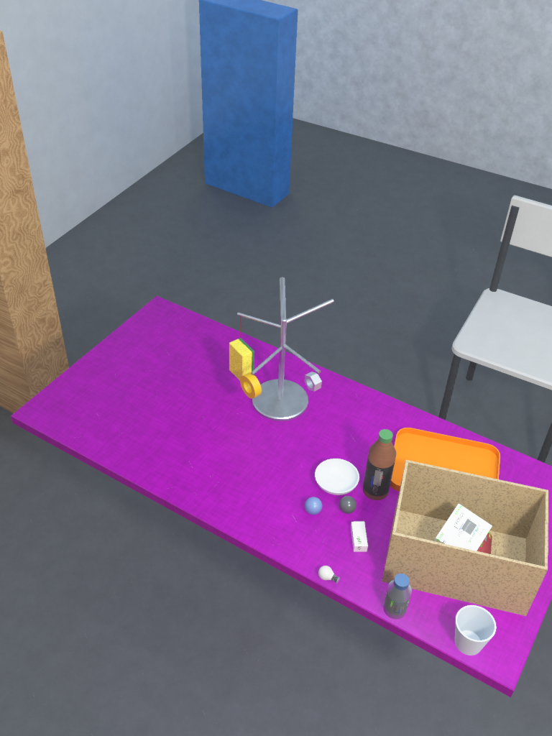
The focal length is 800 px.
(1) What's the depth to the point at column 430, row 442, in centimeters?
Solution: Somewhere near 199 centimetres.
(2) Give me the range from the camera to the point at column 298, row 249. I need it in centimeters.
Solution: That's 396 centimetres.
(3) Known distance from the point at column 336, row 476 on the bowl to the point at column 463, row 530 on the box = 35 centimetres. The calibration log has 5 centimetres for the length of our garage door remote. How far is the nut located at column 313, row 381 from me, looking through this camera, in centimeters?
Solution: That's 188 centimetres.
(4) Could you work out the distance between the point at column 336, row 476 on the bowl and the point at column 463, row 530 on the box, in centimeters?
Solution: 35 centimetres
